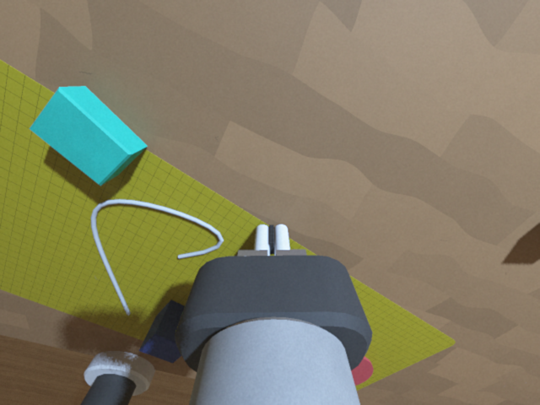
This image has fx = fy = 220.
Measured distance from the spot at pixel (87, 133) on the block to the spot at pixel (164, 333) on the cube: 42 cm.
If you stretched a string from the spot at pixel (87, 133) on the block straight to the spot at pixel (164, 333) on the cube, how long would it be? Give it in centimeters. 42 cm.
